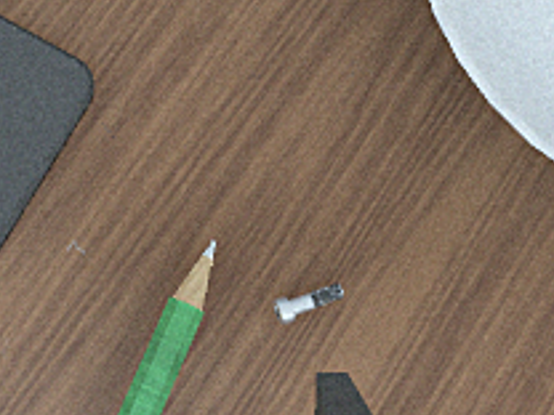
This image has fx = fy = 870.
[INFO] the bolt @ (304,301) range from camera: 26.1 cm
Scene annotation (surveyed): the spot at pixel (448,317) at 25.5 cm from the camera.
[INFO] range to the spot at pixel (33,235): 23.9 cm
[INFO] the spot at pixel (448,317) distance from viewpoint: 25.5 cm
